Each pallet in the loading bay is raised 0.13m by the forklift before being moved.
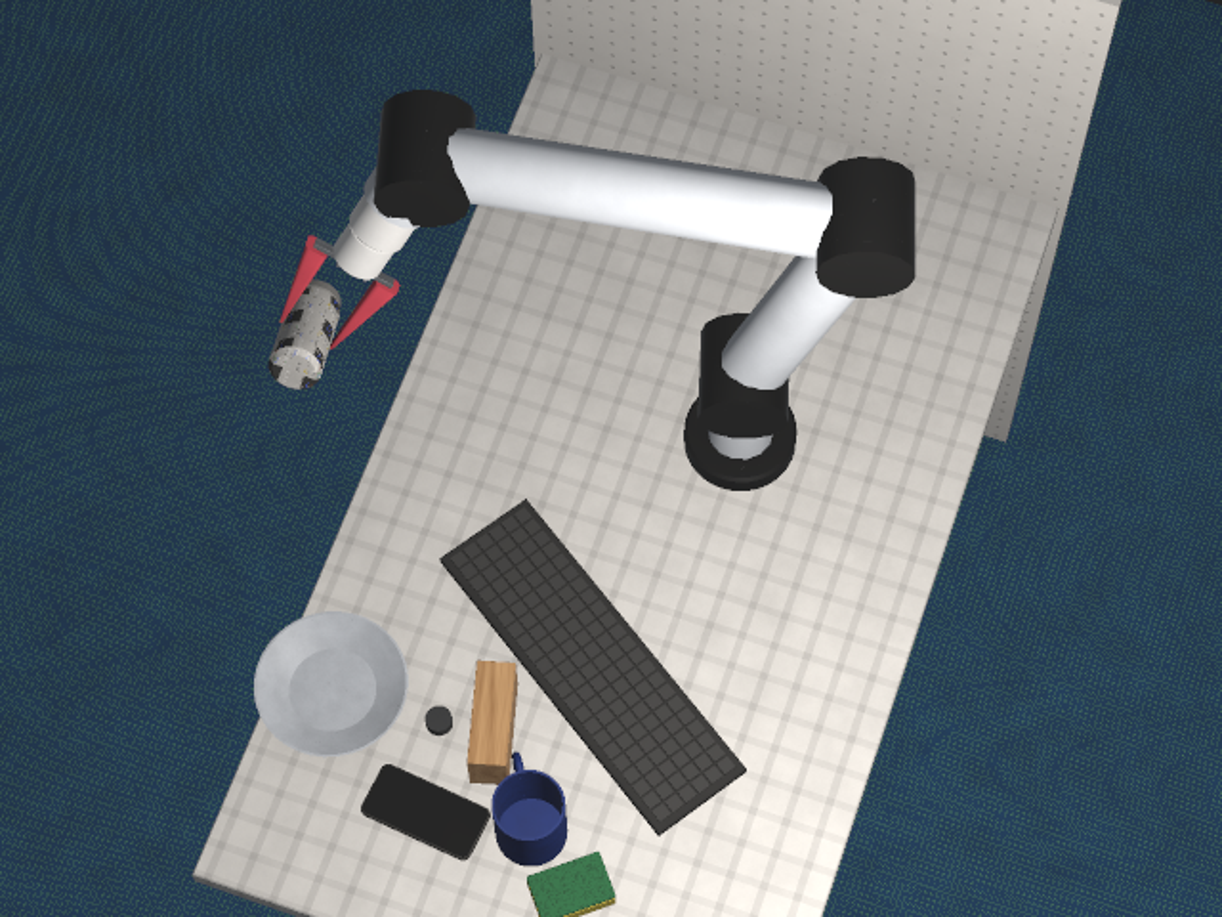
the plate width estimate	0.18m
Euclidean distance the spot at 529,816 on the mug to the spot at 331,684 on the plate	0.29m
